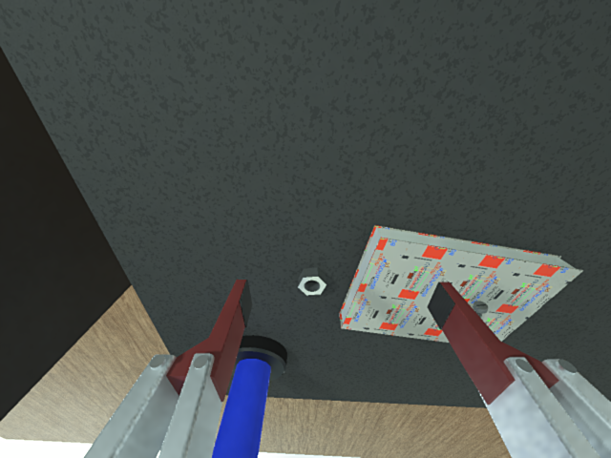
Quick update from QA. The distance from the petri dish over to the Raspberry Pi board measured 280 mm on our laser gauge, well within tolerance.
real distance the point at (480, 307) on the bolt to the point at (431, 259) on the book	79 mm
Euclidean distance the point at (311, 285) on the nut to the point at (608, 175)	260 mm
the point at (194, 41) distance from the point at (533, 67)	210 mm
